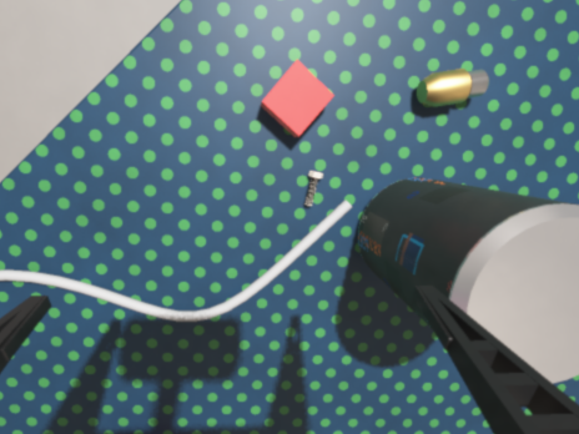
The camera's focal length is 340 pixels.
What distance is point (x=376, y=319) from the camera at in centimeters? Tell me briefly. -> Point (x=376, y=319) is at a depth of 25 centimetres.
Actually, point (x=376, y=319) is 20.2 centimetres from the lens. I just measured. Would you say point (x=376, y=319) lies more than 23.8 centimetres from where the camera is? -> No.
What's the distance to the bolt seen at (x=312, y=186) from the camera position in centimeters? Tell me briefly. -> The distance between the lens and the bolt seen at (x=312, y=186) is 17.6 centimetres.
